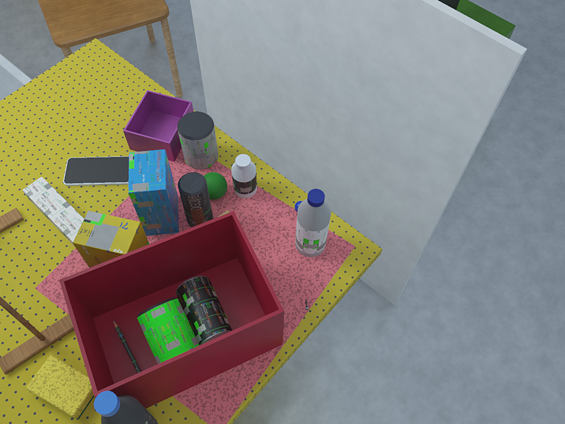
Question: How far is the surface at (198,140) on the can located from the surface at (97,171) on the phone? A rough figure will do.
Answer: 24 centimeters

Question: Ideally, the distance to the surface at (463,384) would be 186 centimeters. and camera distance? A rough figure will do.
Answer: 189 centimeters

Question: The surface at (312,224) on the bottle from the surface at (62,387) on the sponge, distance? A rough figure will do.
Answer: 51 centimeters

